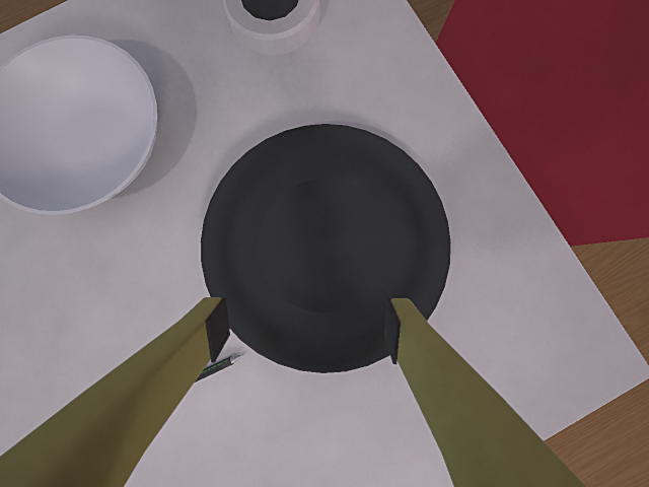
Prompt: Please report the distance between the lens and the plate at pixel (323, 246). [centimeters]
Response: roughly 23.6 cm

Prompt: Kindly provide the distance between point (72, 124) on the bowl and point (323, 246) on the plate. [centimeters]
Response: roughly 26.5 cm

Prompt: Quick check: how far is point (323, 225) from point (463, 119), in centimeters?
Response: roughly 16.5 cm

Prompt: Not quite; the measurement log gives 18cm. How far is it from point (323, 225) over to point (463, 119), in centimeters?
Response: 18 cm

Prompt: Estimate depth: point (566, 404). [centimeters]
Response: roughly 24.2 cm

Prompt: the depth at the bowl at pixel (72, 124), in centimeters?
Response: roughly 27.8 cm

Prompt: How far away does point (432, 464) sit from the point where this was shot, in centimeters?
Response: roughly 23.9 cm

